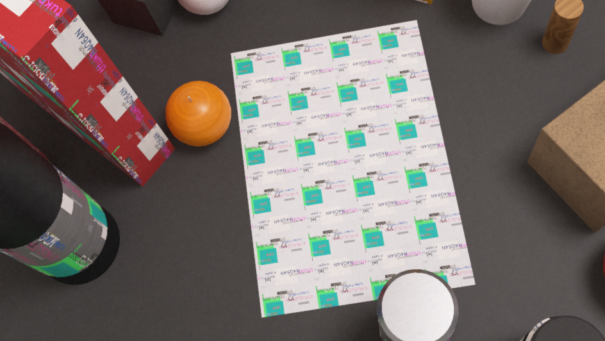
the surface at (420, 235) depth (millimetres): 804
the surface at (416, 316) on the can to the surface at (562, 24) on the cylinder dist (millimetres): 339
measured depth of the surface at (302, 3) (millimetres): 907
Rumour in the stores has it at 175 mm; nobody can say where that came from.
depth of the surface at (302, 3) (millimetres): 907
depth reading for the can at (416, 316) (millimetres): 659
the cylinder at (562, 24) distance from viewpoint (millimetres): 795
